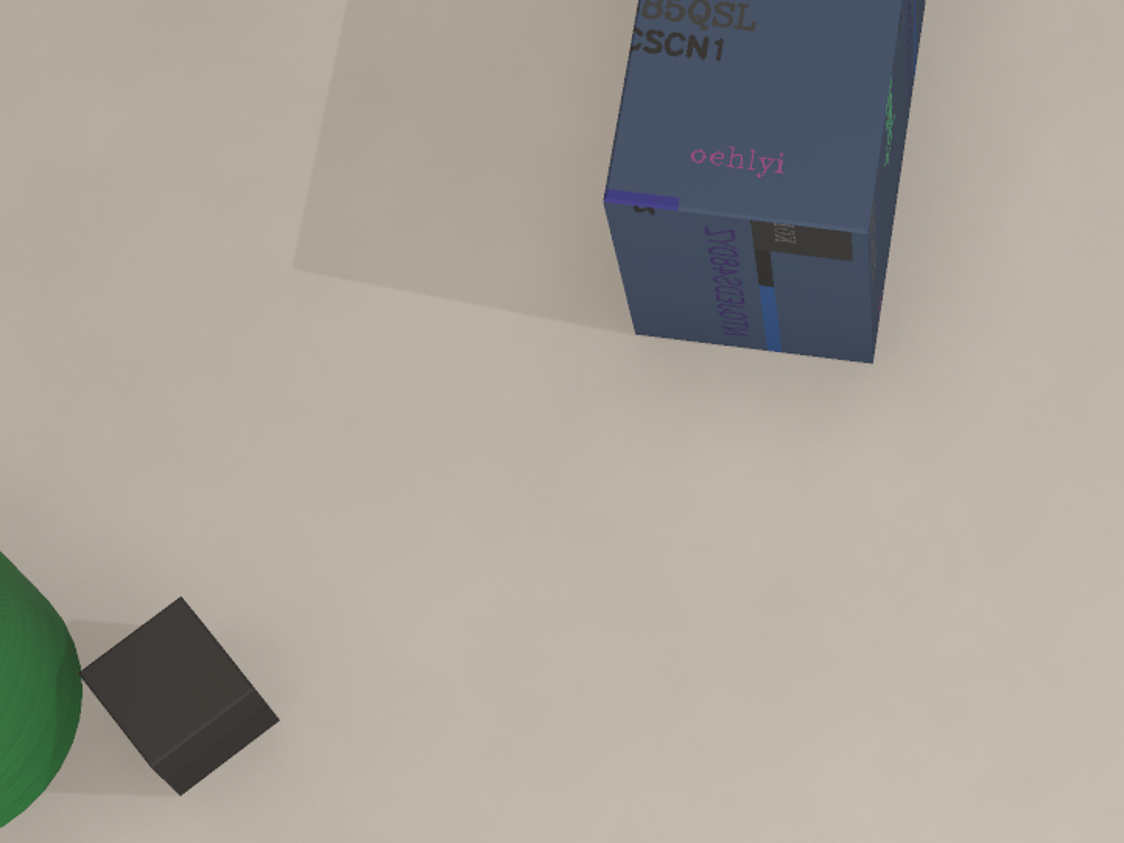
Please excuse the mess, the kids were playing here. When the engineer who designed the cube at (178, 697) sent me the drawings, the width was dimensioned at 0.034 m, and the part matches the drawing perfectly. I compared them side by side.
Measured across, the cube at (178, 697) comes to 0.034 m.
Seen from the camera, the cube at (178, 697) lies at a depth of 0.811 m.
